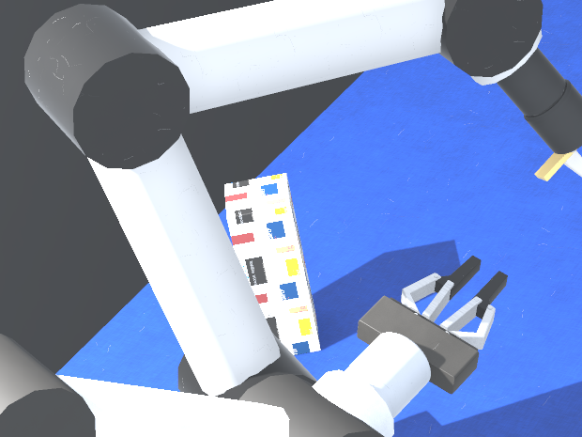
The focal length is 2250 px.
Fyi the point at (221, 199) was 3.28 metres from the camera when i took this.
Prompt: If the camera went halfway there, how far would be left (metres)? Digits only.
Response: 1.64

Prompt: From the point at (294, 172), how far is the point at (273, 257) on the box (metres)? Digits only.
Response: 0.39

